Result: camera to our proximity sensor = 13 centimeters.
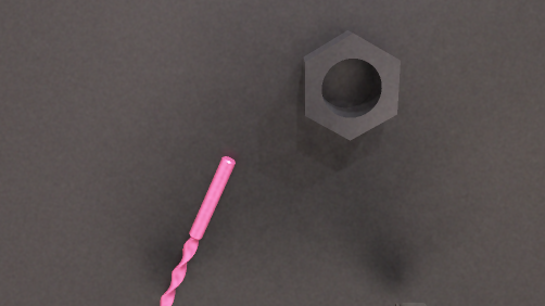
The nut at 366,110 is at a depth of 14 centimeters.
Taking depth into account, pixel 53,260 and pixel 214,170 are 7 centimeters apart.
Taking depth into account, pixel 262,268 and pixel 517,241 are 9 centimeters apart.
